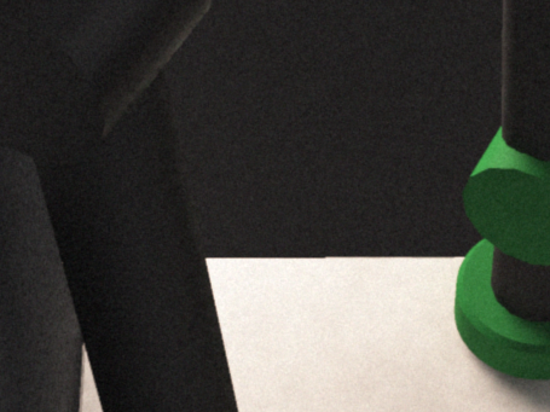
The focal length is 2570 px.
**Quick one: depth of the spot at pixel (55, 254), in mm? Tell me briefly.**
Estimated at 1486 millimetres.

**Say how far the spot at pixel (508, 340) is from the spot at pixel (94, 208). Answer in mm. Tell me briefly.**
Roughly 531 millimetres in a straight line.

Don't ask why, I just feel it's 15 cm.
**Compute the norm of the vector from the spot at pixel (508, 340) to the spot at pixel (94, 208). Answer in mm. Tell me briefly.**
roughly 531 millimetres

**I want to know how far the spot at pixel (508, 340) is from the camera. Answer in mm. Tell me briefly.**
Around 1610 millimetres.

